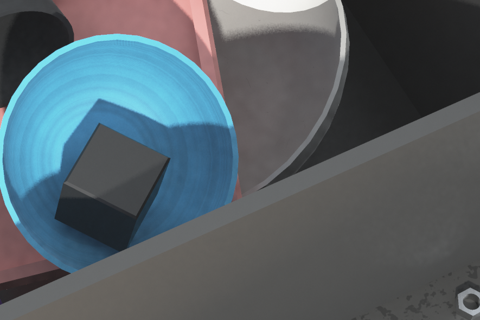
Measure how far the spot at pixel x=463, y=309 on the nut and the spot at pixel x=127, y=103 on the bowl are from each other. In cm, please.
24.9 centimeters
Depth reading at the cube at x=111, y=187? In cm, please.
72.5 centimeters
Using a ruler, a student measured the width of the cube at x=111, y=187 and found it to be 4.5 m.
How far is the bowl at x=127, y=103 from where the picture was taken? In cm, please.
78.2 centimeters
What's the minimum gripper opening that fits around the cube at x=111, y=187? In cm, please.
Roughly 4.5 centimeters. The 4.5 m figure must have the wrong number or unit.
